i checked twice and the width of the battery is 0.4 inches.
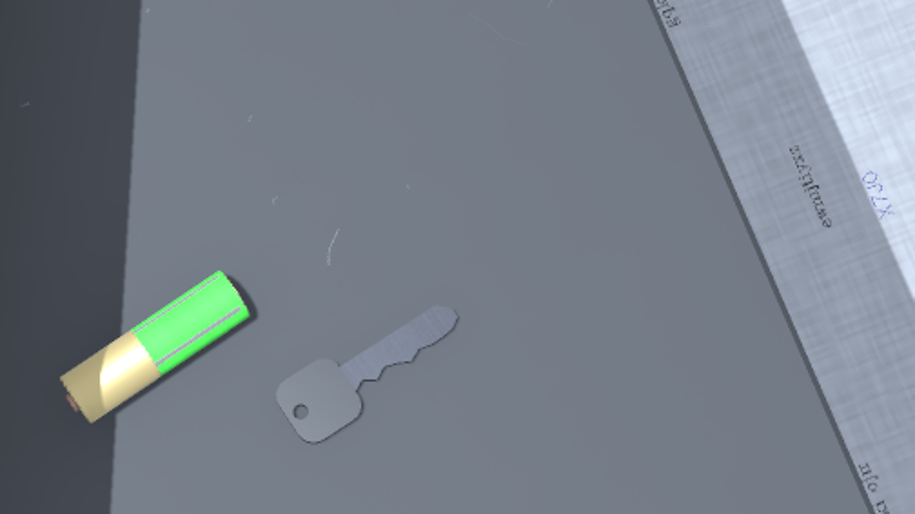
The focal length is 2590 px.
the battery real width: 0.4 inches
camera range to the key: 20 inches
